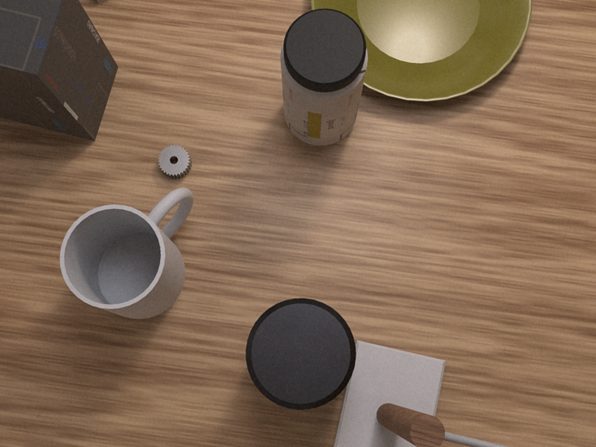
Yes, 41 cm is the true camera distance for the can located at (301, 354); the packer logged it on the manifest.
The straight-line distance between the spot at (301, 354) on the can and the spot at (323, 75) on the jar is 13.9 cm.
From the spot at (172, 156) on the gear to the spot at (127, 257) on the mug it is 6.7 cm.
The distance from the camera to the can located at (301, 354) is 41 cm.
